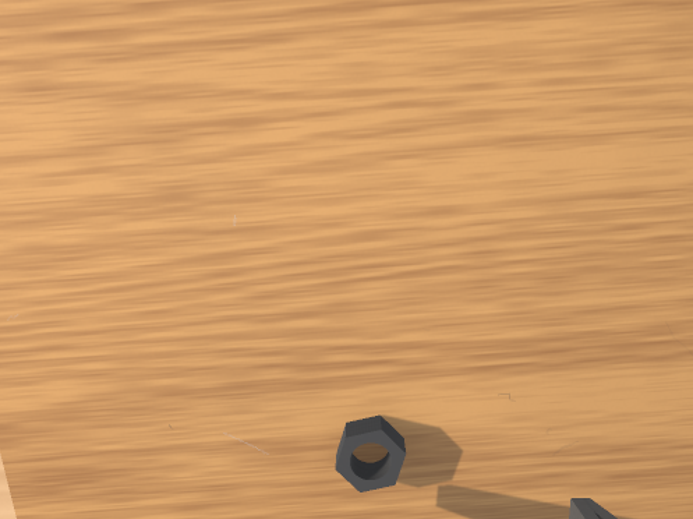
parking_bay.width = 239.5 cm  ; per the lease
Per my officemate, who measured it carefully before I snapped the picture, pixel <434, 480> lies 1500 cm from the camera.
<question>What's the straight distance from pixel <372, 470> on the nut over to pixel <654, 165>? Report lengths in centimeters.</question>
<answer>10.4 cm</answer>
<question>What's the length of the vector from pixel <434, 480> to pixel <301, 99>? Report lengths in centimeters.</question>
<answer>10.4 cm</answer>
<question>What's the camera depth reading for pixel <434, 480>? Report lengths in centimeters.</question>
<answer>Roughly 15.4 cm. The 1500 cm figure must have the wrong number or unit.</answer>
